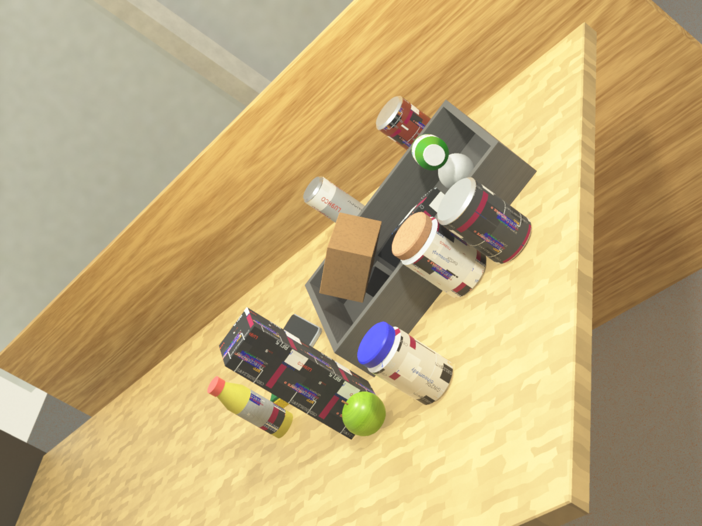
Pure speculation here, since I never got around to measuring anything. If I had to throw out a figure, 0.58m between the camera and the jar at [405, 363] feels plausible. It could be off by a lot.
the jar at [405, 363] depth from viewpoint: 1.42m
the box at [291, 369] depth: 1.53m
